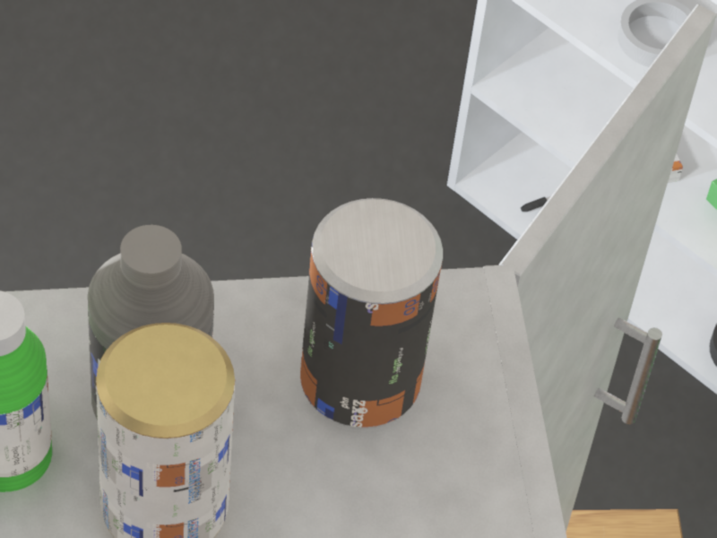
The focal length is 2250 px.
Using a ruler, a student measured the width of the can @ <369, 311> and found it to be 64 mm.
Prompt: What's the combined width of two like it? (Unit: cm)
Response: 12.8

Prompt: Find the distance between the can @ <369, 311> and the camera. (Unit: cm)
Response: 111.2

